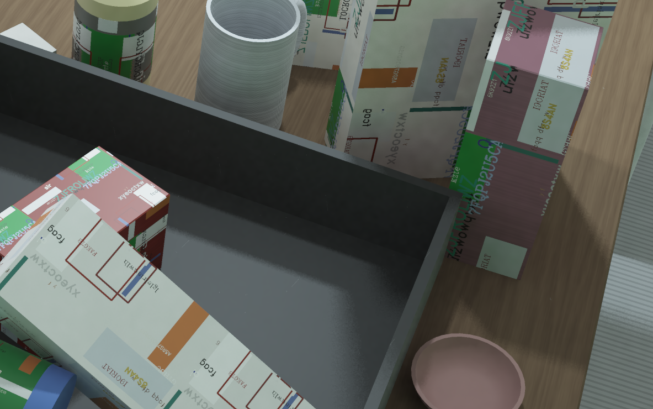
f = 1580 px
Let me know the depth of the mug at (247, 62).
~121.2 centimetres.

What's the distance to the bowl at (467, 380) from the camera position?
~113.1 centimetres.

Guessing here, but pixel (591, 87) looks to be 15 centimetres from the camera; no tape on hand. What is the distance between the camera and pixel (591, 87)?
~139.6 centimetres.

